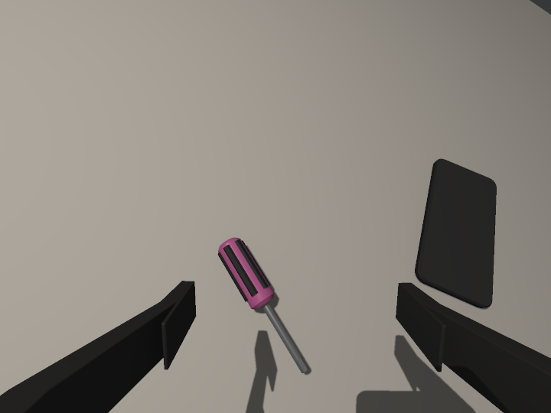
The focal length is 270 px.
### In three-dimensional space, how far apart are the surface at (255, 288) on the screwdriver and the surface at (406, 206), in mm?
194mm.

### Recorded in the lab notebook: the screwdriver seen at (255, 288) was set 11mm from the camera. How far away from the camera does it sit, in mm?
Roughly 223mm. The 11mm figure must have the wrong number or unit.

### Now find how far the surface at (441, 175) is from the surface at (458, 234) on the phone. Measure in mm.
72mm.

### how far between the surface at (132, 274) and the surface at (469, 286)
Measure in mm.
315mm.

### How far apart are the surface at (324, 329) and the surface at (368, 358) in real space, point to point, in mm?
44mm.

